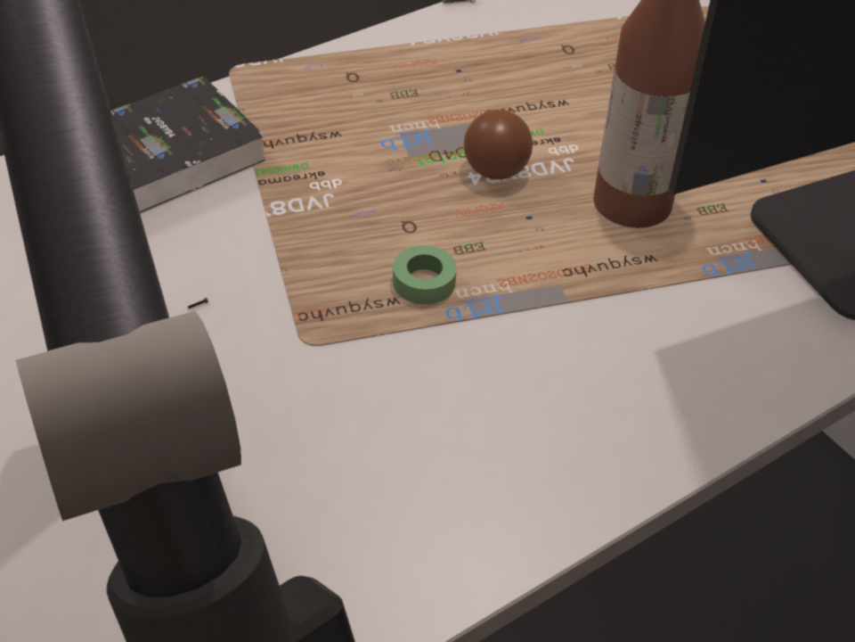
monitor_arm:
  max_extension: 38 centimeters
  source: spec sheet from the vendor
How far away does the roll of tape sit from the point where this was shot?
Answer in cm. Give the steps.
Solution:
Real span ≈ 5.5 cm
Opposite edges: (393, 275), (455, 275)
Apparent span = 455 − 393 = 62 px
Focal length ≈ 1250 px
Distance = focal length × real span ÷ apparent span = 1250 × 5.5 ÷ 62 = 110.9 cm
